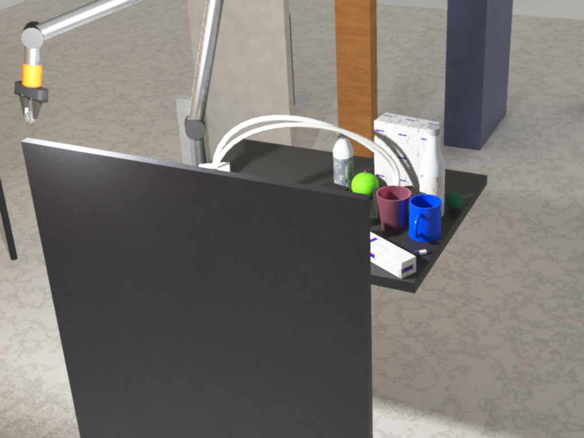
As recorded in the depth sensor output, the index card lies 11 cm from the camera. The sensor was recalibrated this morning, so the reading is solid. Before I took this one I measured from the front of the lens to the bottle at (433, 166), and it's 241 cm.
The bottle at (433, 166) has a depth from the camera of 241 cm.
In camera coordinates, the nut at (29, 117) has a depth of 250 cm.
